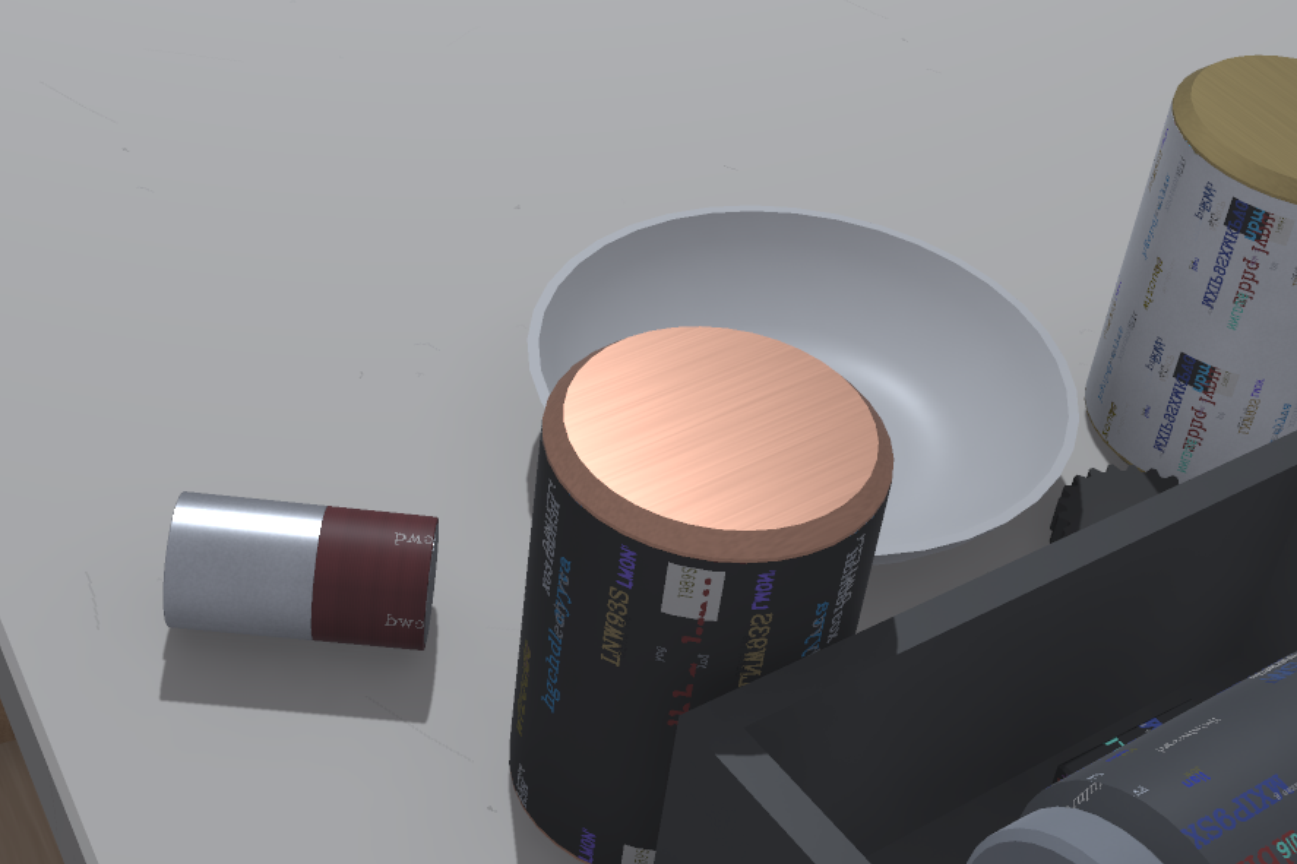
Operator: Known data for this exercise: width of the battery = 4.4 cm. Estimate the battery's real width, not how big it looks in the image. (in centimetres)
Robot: 4.4 cm
